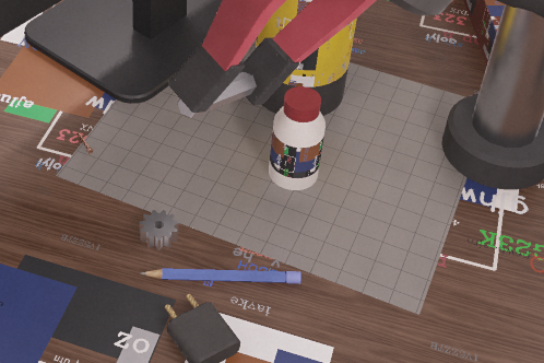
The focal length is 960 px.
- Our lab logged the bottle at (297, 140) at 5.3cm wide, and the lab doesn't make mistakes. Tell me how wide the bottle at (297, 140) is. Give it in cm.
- 5.3cm
